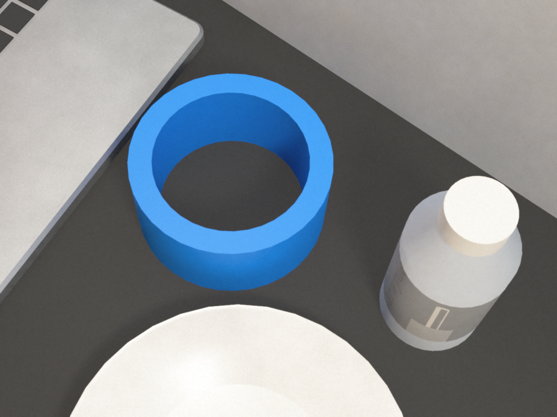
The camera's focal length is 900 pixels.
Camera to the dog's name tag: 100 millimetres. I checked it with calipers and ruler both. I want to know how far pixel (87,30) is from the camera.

505 millimetres

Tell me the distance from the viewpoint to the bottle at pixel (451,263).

368 millimetres

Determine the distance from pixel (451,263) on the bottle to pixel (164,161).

168 millimetres

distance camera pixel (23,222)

452 millimetres

